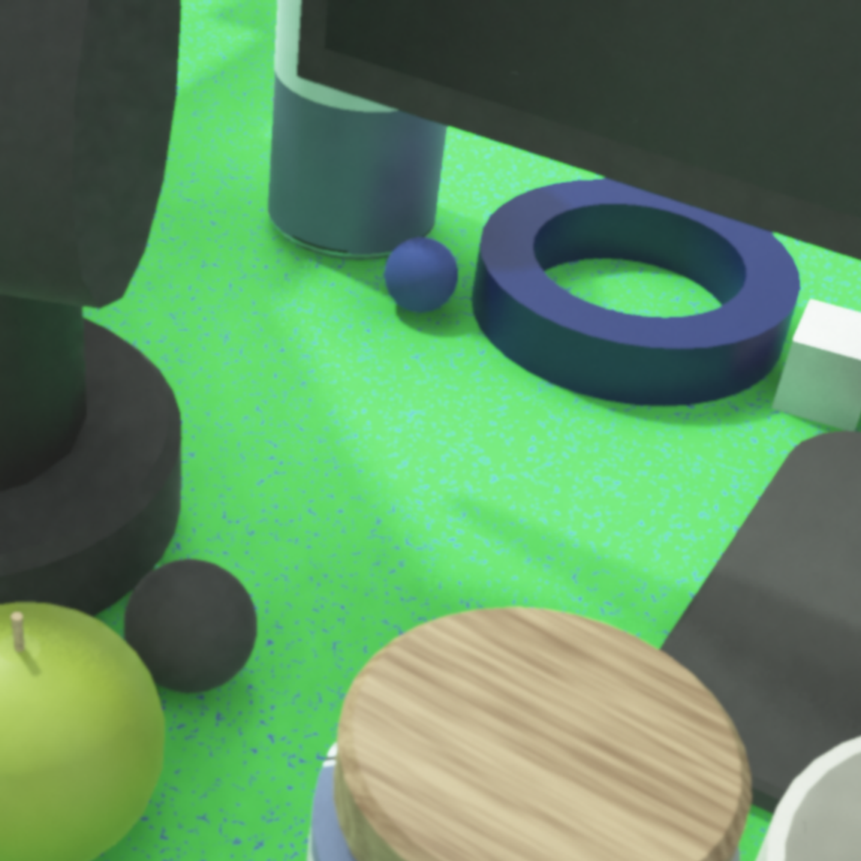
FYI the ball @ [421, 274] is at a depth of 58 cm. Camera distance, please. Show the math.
Distance ≈ 58.0 cm (as stated)
Answer: 58.0 cm
